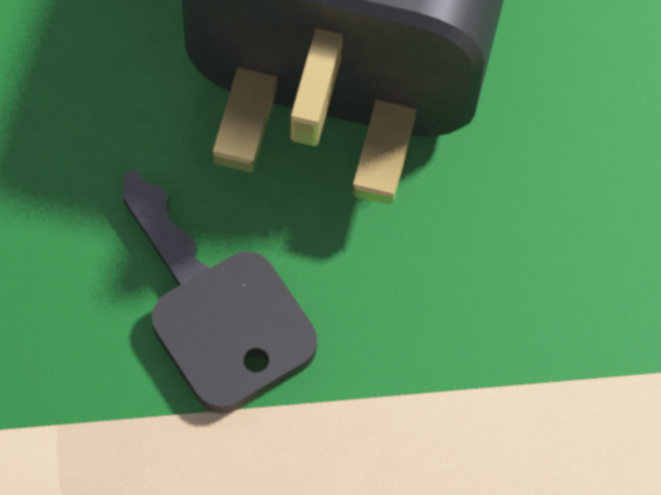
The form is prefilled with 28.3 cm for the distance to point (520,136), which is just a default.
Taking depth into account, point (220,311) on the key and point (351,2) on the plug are 5.3 cm apart.
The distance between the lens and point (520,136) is 39.5 cm.
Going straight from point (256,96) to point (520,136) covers 4.4 cm.
